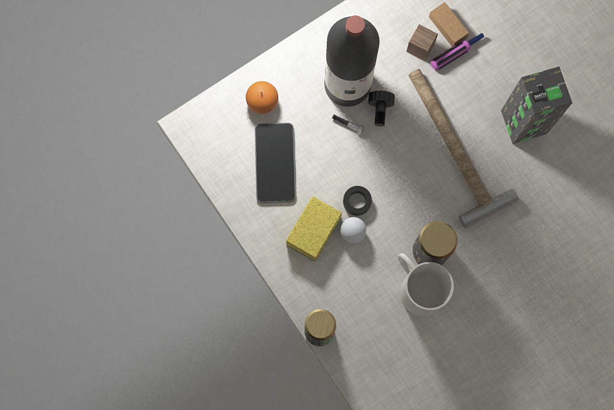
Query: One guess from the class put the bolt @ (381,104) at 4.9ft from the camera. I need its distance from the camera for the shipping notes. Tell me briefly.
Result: 6.6ft, roughly.
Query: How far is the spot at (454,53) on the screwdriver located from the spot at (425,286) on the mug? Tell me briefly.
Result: The distance is about 1.4ft.
